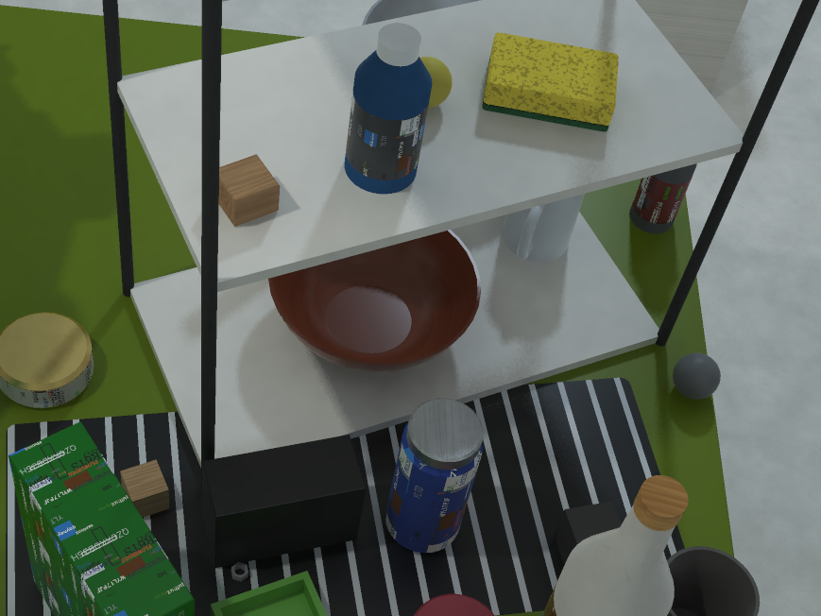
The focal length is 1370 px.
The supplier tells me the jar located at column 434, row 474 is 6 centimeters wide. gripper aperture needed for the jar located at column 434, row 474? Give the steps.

True size: about 6.0 cm (as stated)
No estimate is needed, so the answer is 6.0 cm.
